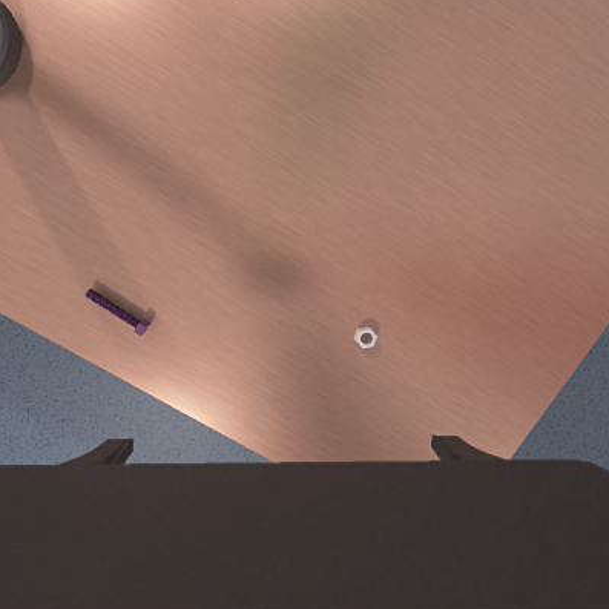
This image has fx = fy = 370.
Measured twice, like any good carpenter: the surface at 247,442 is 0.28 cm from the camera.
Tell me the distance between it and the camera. About 40.2 cm, going by the photo. Is 0.28 cm a typo?
